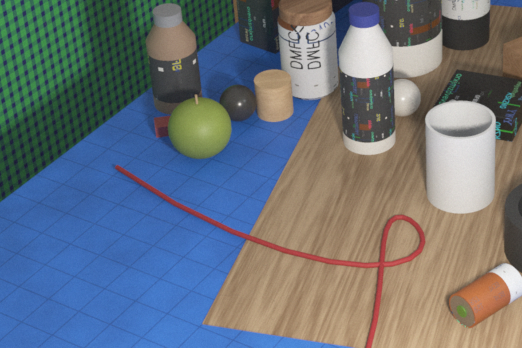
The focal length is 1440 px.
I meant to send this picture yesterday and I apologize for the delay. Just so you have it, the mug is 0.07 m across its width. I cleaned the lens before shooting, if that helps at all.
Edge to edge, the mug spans 0.07 m.
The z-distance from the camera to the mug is 1.46 m.
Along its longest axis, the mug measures 0.12 m.
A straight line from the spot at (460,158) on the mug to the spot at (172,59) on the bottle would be 0.38 m long.
